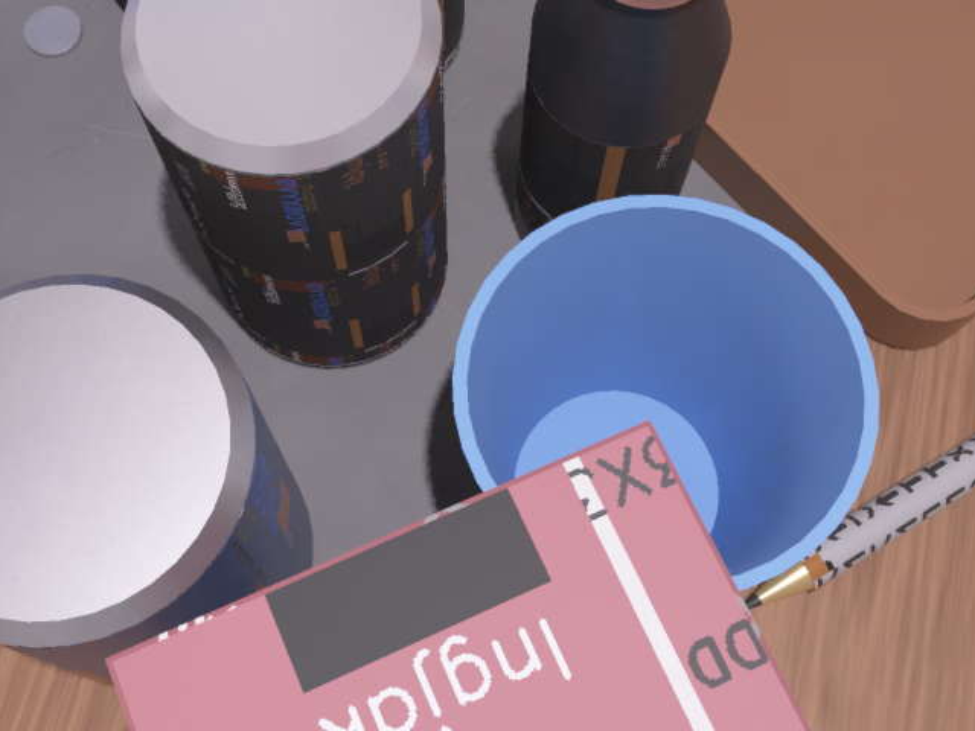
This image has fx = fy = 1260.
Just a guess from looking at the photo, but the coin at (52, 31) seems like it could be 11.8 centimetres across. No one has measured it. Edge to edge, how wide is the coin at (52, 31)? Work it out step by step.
Depth ≈ 39.4 cm
Edges: (33, 51), (72, 11)
Span in the image = sqrt((72 - 33)^2 + (51 - 11)^2) = 56 px
Real span = depth * span in the image / focal length = 39.4 * 56 / 1260 = 1.8 cm
